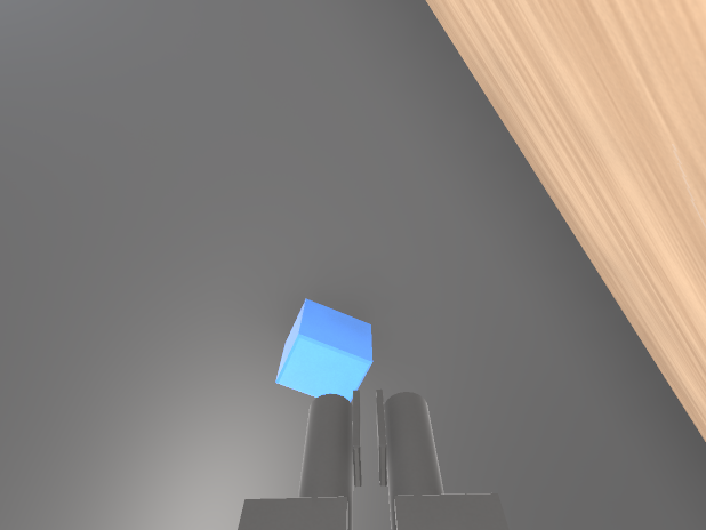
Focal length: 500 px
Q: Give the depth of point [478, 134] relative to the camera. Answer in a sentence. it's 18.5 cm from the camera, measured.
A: I'll go with the given 18.5 cm.
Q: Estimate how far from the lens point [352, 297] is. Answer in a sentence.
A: The depth is 21.2 cm.
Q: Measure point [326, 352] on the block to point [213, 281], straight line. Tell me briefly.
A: Straight line: 5.9 cm.
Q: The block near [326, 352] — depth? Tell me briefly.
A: 18.8 cm from the camera.
